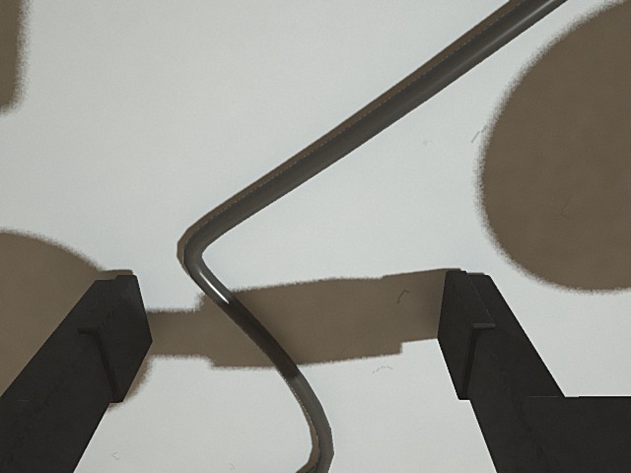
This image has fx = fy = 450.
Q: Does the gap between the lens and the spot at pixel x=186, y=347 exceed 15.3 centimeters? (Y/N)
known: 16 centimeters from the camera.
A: Y
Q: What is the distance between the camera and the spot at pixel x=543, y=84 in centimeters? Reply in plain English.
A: It's 11.5 centimeters away.
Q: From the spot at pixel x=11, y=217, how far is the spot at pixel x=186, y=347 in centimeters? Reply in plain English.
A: Straight line: 7 centimeters.
